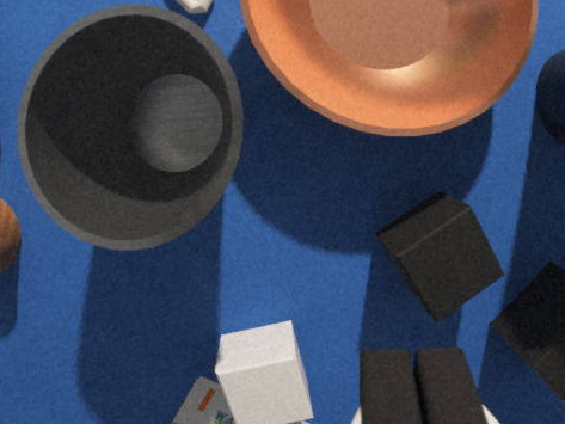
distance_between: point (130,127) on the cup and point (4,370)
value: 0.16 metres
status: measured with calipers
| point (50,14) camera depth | 0.18 metres |
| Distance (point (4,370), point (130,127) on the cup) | 0.16 metres |
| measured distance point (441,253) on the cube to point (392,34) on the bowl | 0.1 metres |
